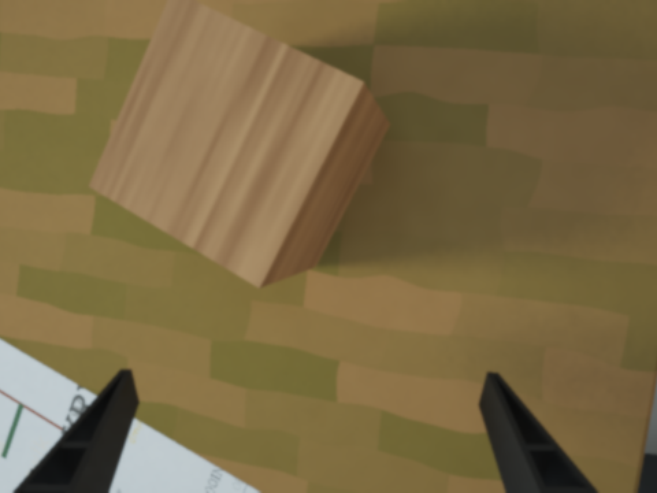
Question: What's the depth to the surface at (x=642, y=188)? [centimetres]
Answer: 17.1 centimeters or so.

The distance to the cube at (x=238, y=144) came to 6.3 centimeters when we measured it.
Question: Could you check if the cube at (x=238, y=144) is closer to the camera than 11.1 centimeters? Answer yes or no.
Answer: yes

